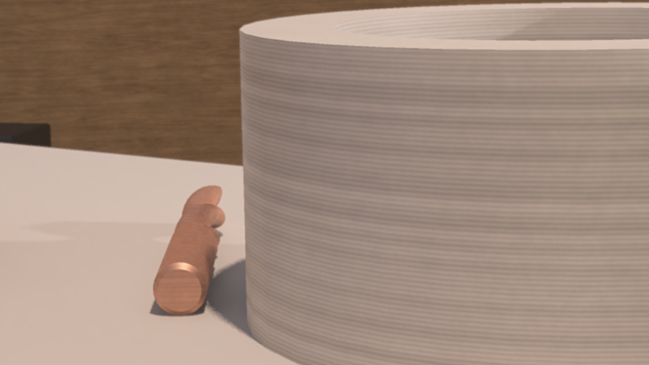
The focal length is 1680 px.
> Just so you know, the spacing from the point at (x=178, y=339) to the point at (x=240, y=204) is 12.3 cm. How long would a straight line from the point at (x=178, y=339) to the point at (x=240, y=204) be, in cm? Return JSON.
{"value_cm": 12.3}
